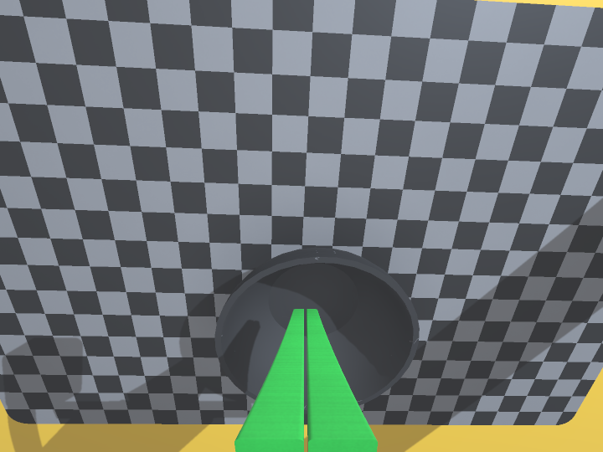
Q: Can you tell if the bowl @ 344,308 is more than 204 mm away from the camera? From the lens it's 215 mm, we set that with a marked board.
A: Yes.
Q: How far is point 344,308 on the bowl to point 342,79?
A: 144 mm.
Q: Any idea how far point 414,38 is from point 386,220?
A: 98 mm.
